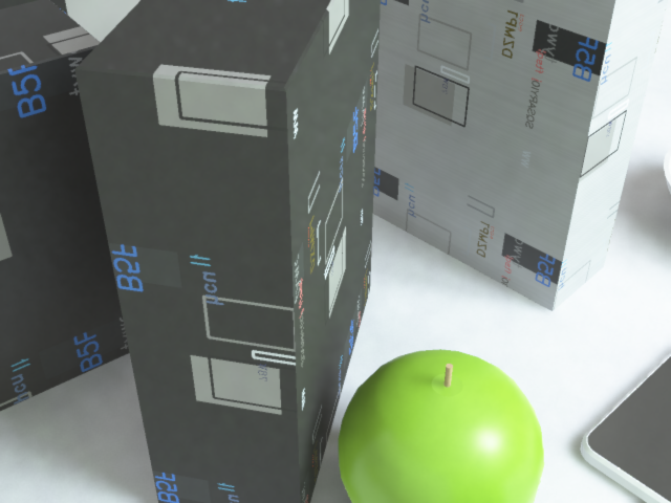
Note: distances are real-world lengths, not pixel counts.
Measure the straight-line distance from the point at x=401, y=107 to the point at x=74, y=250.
19.5 cm
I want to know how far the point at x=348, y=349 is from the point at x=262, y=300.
15.2 cm
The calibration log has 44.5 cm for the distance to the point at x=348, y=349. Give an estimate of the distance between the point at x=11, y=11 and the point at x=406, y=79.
20.2 cm
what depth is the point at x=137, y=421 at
42.6 cm
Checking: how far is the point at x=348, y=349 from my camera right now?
44.5 cm
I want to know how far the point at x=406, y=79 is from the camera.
48.5 cm
